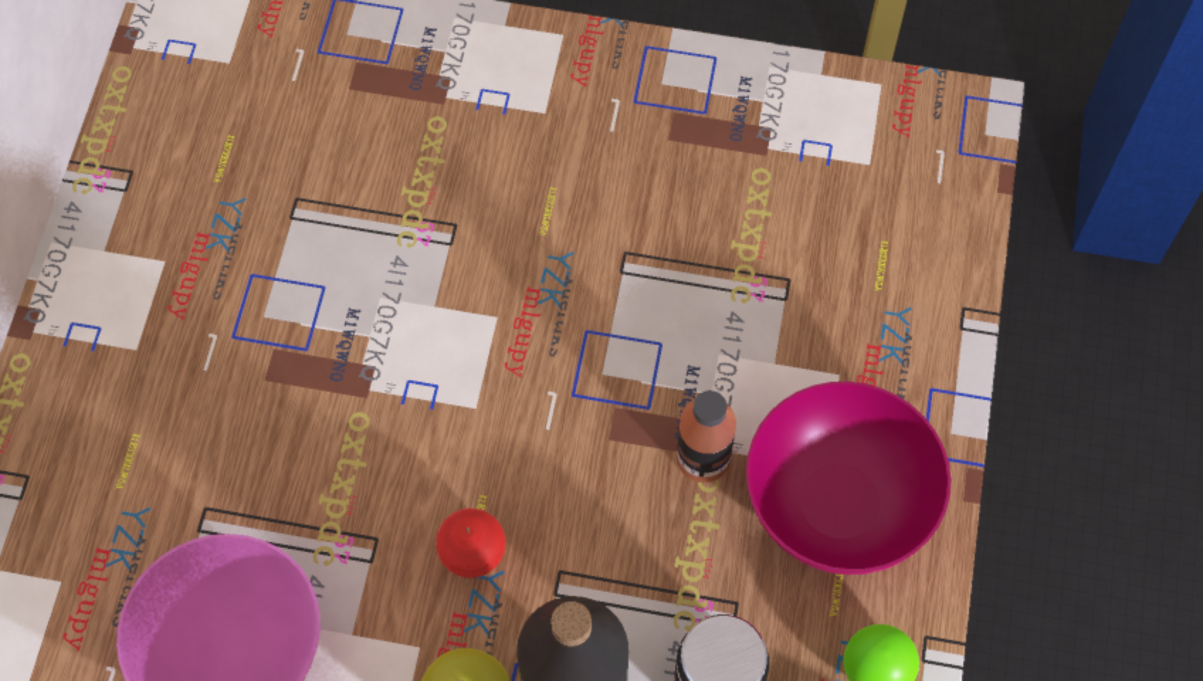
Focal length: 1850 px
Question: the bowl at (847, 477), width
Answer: 0.19 metres

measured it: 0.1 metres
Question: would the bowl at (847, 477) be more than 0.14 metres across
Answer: No

